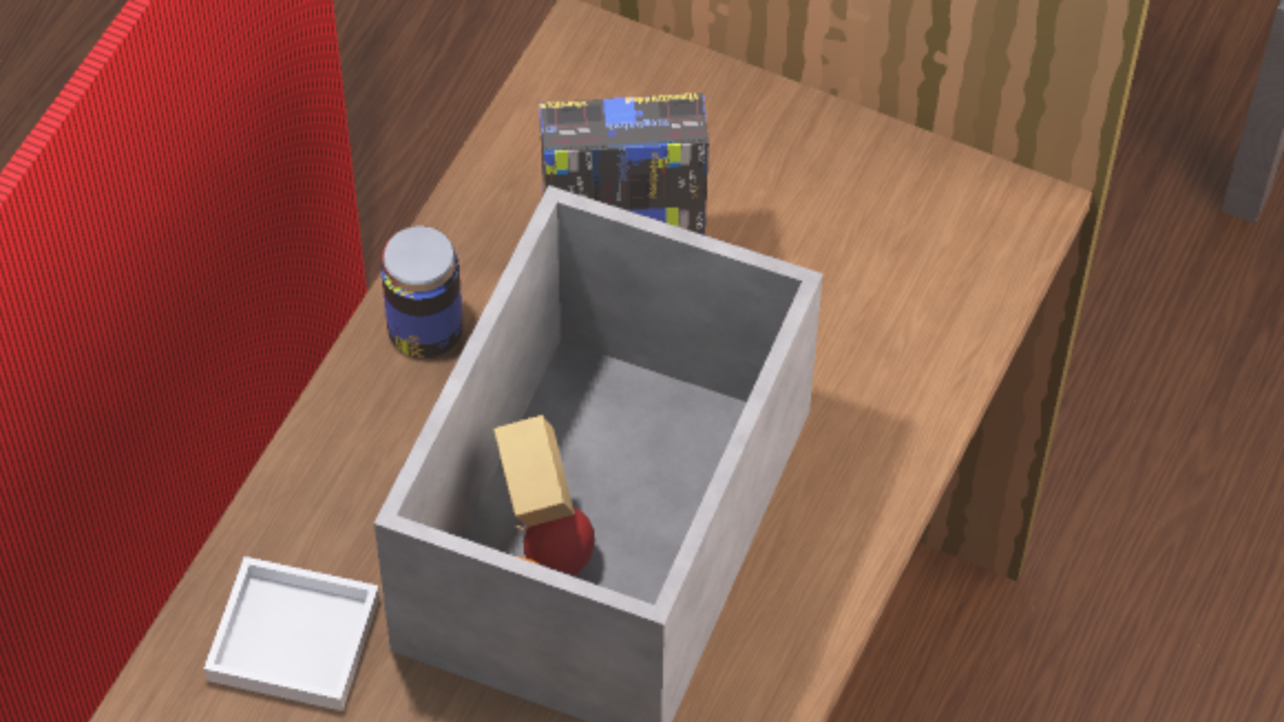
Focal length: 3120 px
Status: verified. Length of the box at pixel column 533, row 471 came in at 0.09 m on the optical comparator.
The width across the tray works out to 0.13 m.
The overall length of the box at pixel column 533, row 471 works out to 0.09 m.
